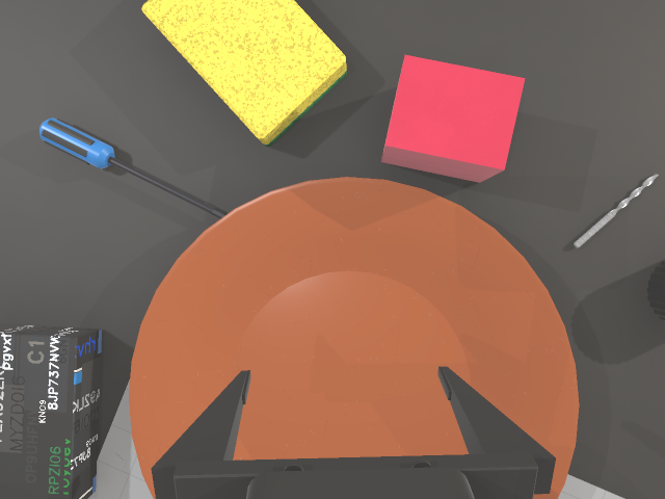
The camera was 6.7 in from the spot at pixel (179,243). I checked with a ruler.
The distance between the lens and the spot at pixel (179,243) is 6.7 in.
